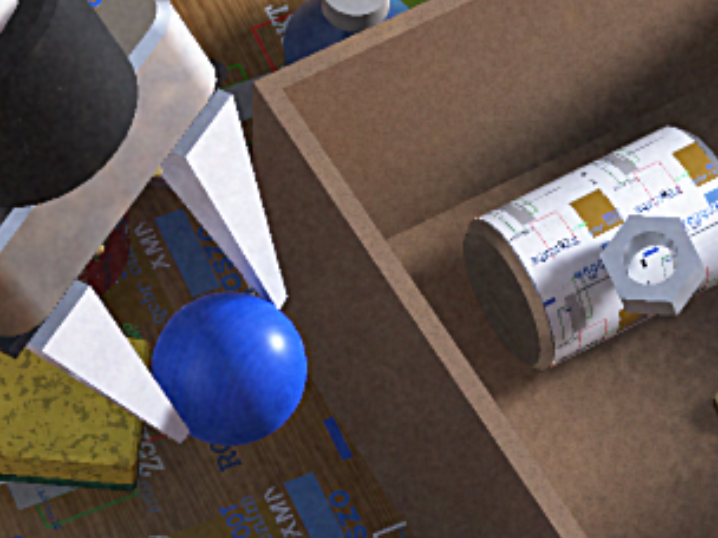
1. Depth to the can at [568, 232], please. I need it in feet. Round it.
5 feet
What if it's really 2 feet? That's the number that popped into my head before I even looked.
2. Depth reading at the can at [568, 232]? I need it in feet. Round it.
5 feet
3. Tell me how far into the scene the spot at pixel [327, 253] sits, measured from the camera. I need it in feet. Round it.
5 feet
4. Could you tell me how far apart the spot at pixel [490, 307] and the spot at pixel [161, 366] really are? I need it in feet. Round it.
1 foot
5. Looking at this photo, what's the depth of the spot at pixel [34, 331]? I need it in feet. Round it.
4 feet
